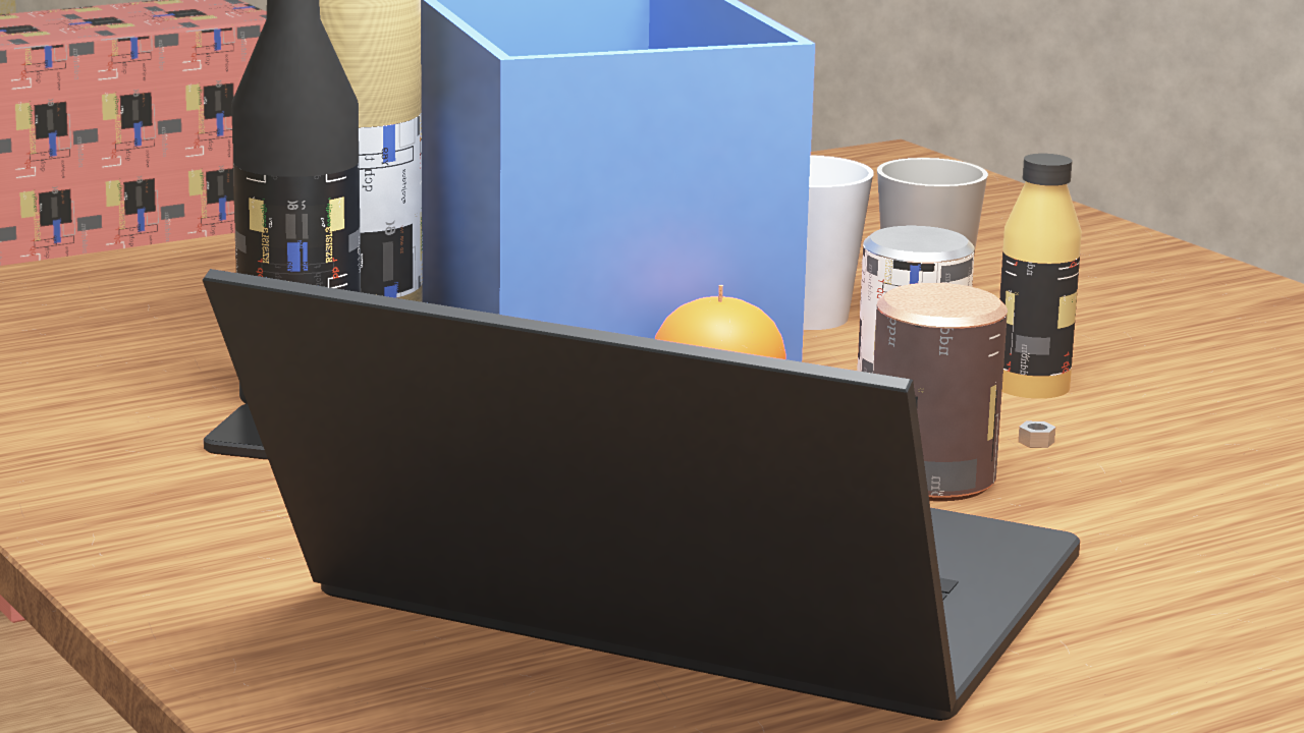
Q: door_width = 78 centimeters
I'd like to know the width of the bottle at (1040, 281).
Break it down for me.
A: Distance from the camera ≈ 172.9 cm
Edges: (1002, 273), (1078, 278)
Span in the image = sqrt((1078 - 1002)^2 + (278 - 273)^2) = 76 px
Focal length ≈ 2760 px
Physical span = distance from the camera * span in the image / focal length = 172.9 * 76 / 2760 = 4.8 cm
